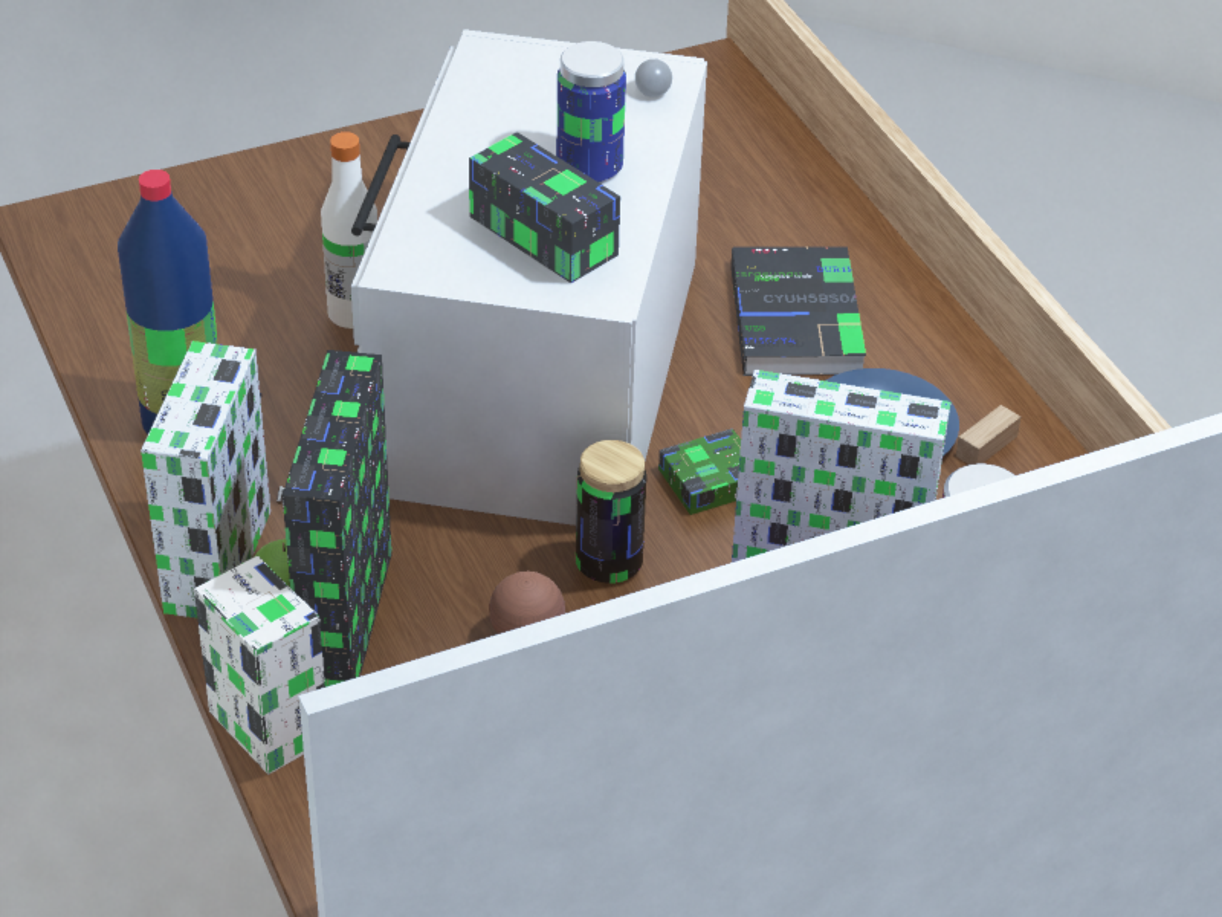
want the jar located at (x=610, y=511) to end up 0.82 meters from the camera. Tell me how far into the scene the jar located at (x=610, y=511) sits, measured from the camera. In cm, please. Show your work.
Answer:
Physical size ≈ 6.5 cm
Edges: (576, 511), (643, 511)
Size in the image = 643 - 576 = 67 px
Focal length ≈ 2500 px
Distance from the camera = focal length × physical size / size in the image = 2500 × 6.5 / 67 = 242.5 cm
